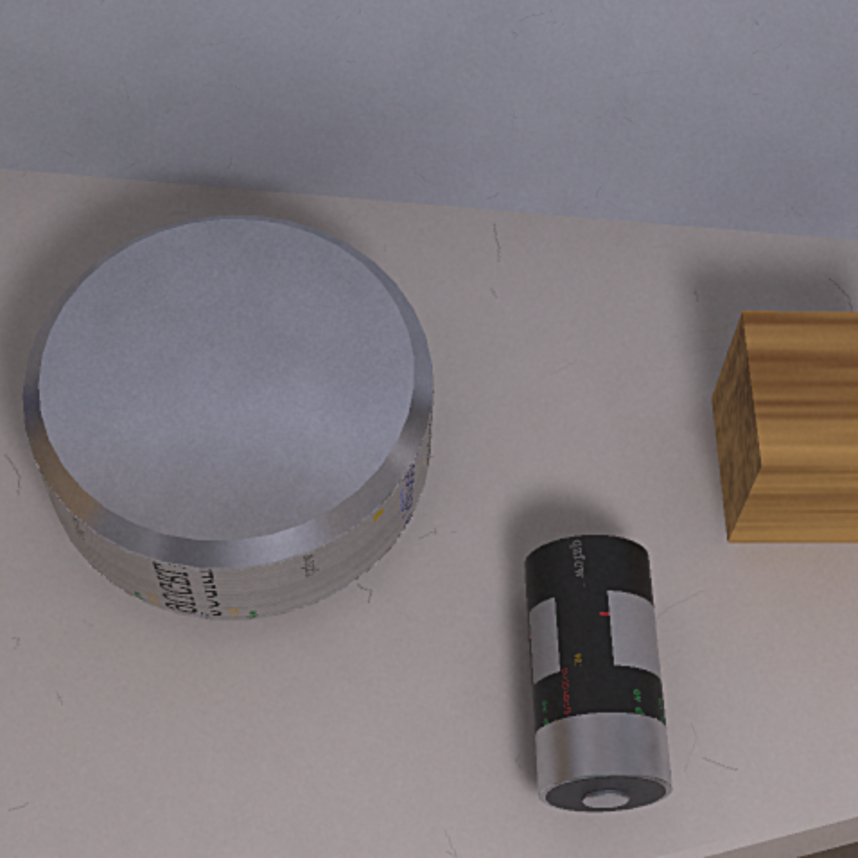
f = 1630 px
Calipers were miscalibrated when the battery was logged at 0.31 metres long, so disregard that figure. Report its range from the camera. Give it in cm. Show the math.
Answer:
True size ≈ 5.4 cm
Endpoints: (582, 535), (607, 810)
Apparent size = √((607 − 582)² + (810 − 535)²) = 276 px
Depth = focal length × true size ÷ apparent size = 1630 × 5.4 ÷ 276 = 31.9 cm
